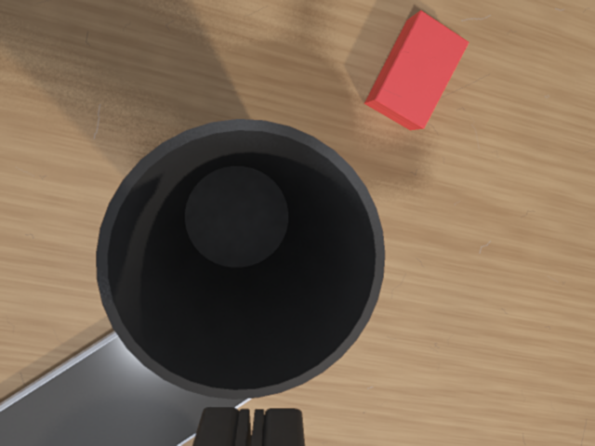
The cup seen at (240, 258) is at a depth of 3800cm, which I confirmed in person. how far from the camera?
It looks closer to 22.3cm, so I'd double-check that 3800cm.
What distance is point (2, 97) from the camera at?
The depth is 19.8cm.
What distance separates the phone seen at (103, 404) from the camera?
It's 21.9cm away.
